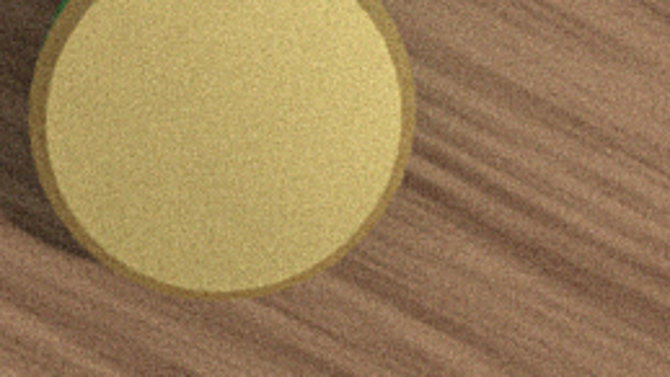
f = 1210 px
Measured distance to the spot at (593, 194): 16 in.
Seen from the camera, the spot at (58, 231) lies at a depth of 15 in.
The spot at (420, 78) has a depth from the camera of 15 in.
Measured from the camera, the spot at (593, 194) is 16 in away.
